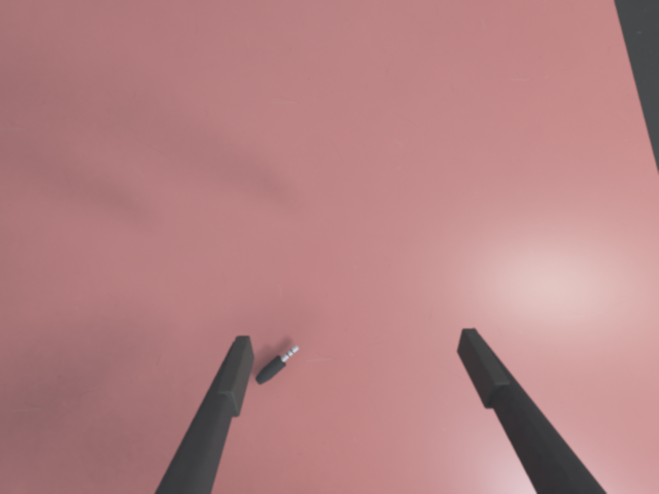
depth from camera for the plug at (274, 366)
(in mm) Roughly 201 millimeters.
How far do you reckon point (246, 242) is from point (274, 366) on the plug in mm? Looks like 89 millimeters.
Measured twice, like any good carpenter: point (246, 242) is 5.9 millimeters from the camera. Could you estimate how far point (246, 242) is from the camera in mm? It looks closer to 217 millimeters, so I'd double-check that 5.9 millimeters.
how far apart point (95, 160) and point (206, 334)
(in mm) Estimated: 151 millimeters.
